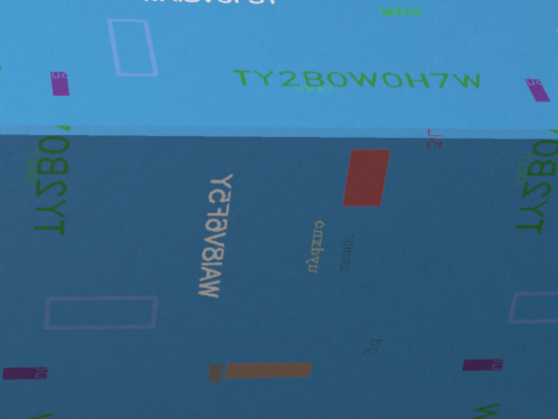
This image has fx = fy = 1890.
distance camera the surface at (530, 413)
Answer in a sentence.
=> I'd estimate 24.8cm.
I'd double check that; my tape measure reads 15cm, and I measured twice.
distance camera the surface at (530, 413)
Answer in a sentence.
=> It's 15cm.
